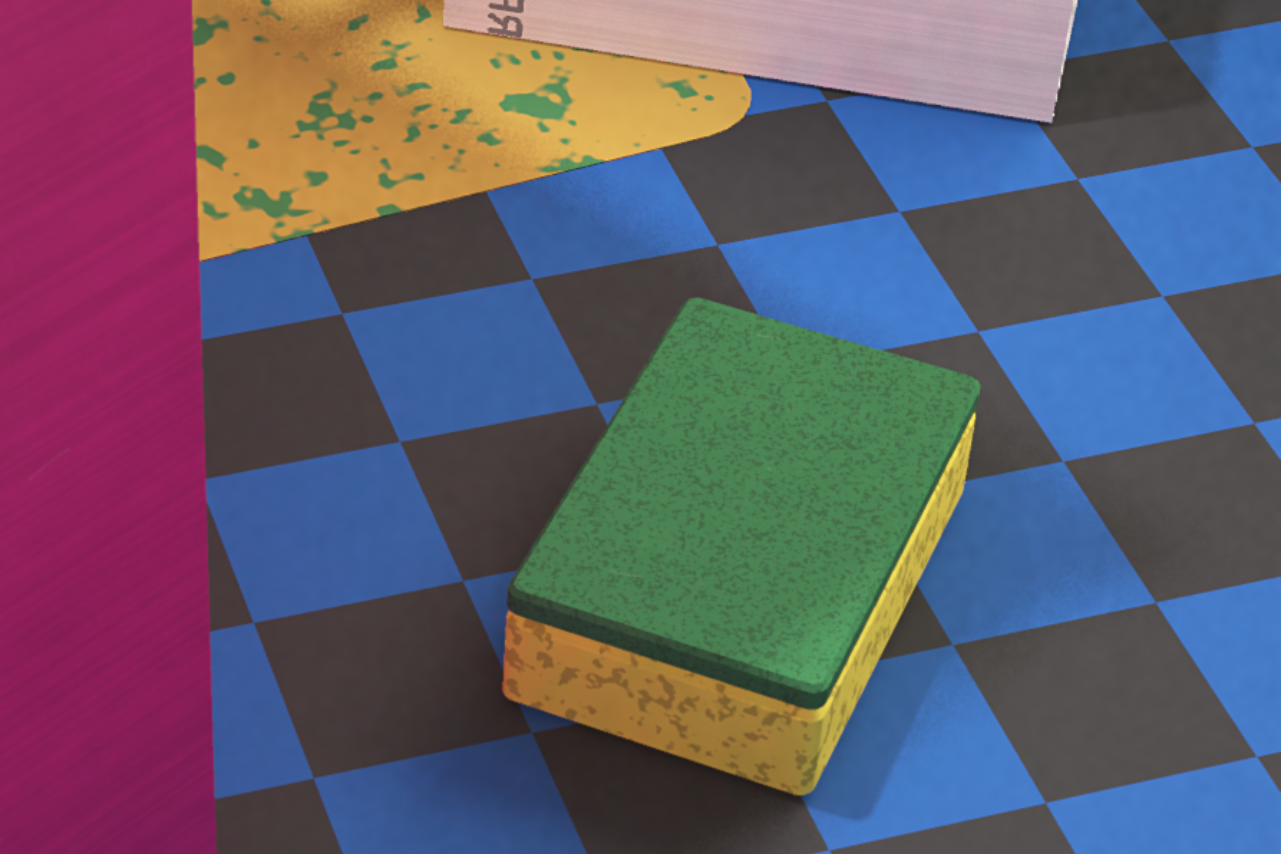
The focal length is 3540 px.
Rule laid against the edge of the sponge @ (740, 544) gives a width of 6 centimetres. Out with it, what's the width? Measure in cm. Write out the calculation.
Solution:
True span: about 6.0 cm (your figure)
There's nothing to calculate: the width is 6.0 cm.
